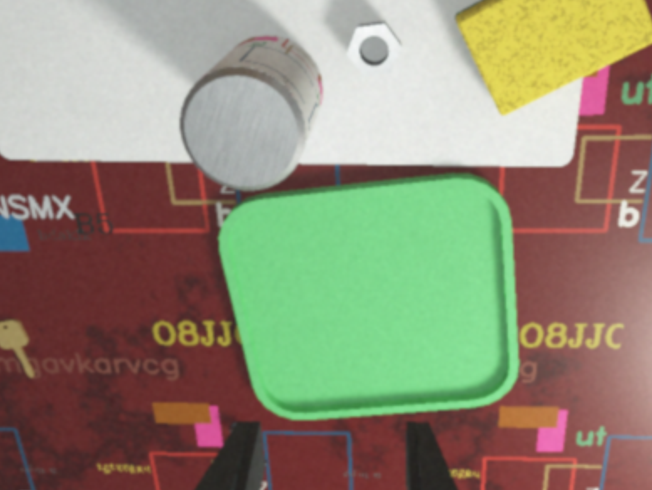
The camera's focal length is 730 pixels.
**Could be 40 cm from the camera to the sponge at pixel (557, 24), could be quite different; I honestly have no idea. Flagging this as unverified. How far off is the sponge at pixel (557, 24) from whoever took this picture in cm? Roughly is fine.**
Roughly 46 cm

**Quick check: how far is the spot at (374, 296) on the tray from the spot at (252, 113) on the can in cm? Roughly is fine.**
Roughly 22 cm

